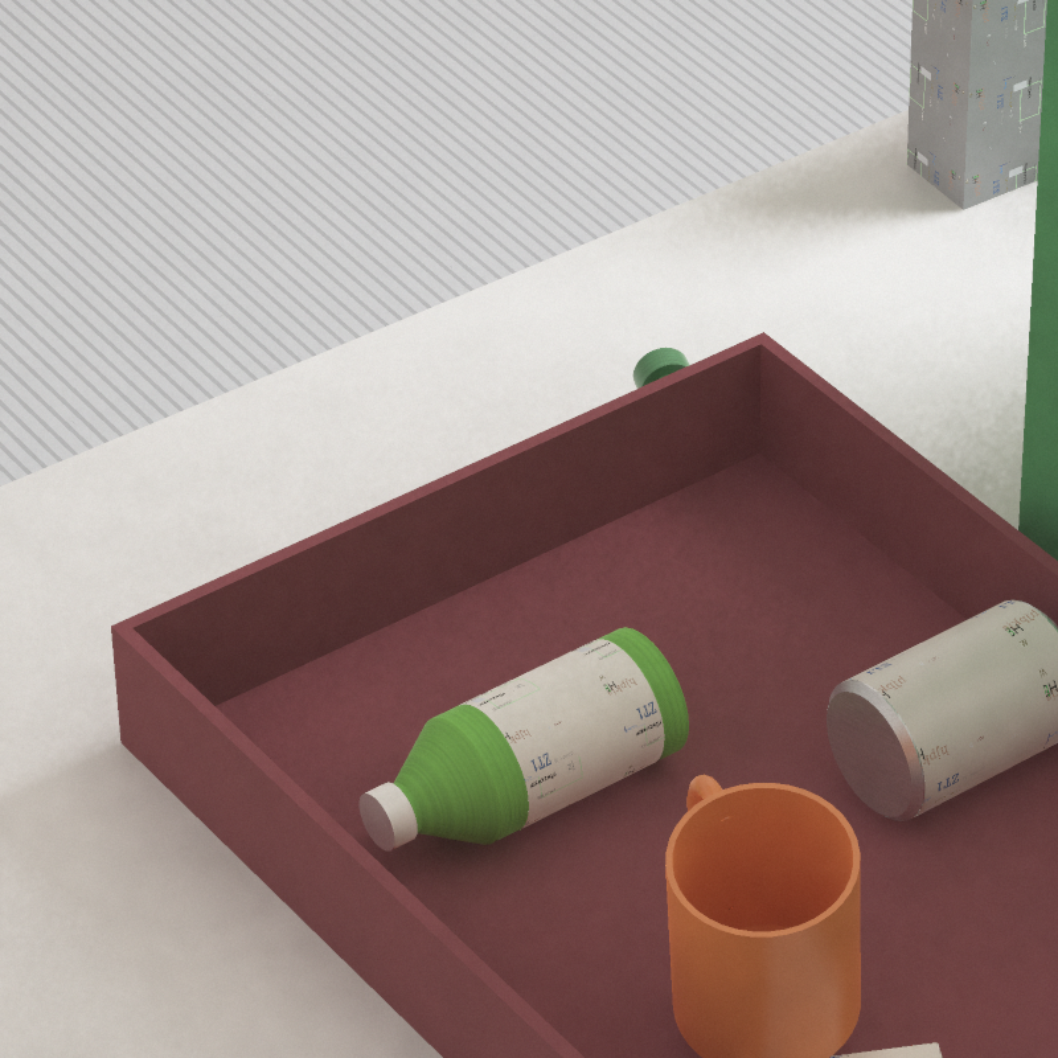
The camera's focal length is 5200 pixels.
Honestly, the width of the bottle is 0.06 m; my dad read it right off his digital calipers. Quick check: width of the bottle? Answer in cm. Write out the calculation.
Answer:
Physical span ≈ 6.0 cm (from the question)
So the width is 6.0 cm.
